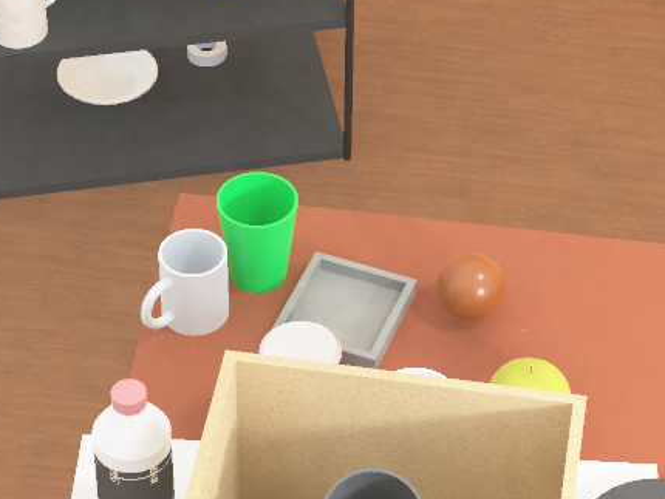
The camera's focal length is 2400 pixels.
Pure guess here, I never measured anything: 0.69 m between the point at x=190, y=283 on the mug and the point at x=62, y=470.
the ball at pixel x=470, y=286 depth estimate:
2.28 m
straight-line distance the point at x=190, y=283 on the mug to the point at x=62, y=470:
0.92 m
